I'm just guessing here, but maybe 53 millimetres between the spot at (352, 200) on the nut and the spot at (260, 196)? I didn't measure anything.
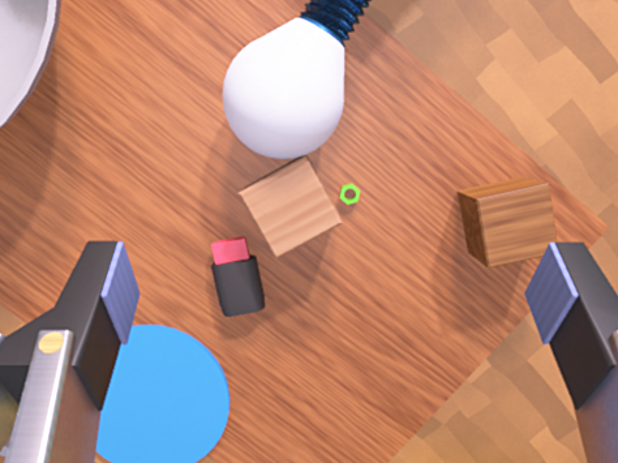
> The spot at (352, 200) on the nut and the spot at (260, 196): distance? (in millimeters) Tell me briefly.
approx 56 millimetres
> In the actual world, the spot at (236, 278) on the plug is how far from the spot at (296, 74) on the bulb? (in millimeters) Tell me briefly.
About 112 millimetres apart.
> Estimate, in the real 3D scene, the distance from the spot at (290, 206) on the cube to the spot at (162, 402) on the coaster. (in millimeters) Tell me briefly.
Somewhere around 142 millimetres.
